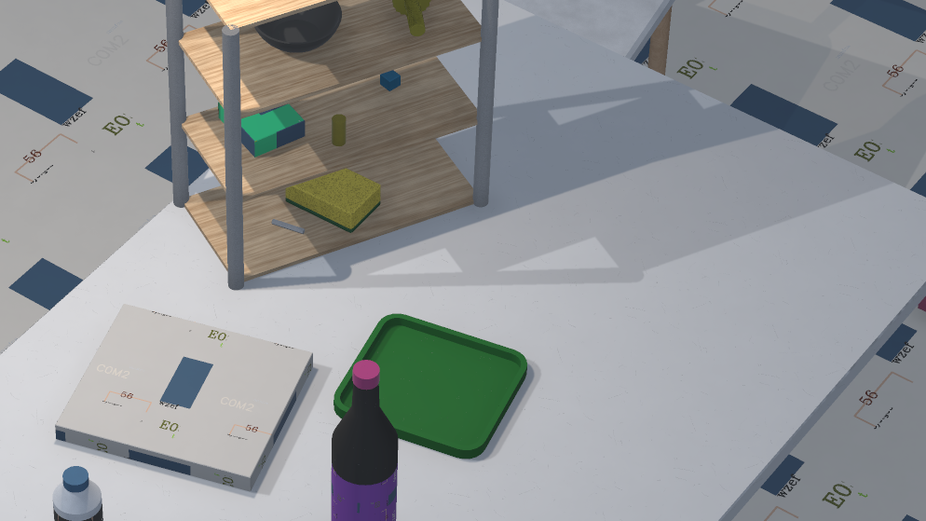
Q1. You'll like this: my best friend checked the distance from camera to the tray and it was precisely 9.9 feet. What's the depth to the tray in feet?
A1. 9.9

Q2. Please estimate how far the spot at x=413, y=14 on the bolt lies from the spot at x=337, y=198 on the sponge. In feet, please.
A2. 0.7

